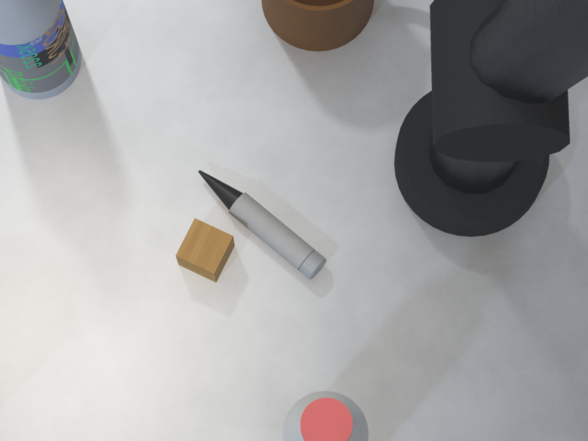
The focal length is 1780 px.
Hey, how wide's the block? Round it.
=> 3 cm
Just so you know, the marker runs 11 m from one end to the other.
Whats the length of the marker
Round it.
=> It looks closer to 11 cm, so I'd double-check that 11 m.
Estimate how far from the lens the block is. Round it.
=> 116 cm
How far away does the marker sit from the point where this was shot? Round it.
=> 118 cm
